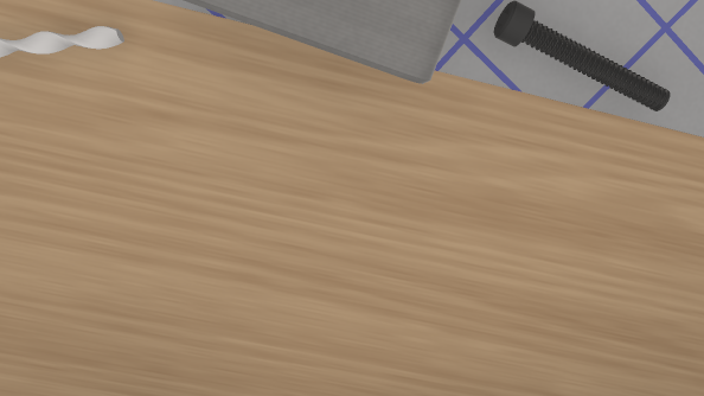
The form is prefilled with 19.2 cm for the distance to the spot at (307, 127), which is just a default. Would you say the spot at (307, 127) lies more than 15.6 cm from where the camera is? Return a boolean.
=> False
